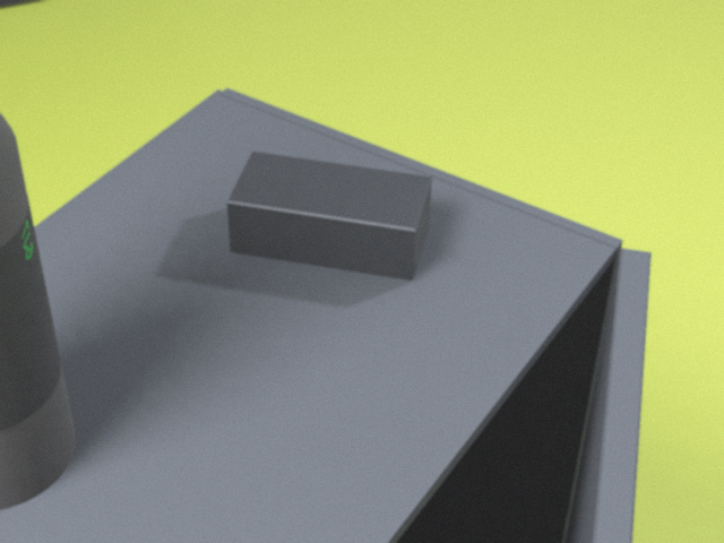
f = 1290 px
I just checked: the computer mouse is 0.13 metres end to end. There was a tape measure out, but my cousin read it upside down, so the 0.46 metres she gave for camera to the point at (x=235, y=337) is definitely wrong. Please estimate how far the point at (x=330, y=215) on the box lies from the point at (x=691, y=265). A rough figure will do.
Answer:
Approx. 0.94 metres.
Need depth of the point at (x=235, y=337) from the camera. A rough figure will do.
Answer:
Approx. 0.54 metres.
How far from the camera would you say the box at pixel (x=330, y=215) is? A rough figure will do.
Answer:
Approx. 0.56 metres.
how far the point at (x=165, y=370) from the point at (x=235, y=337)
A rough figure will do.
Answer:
Approx. 0.03 metres.
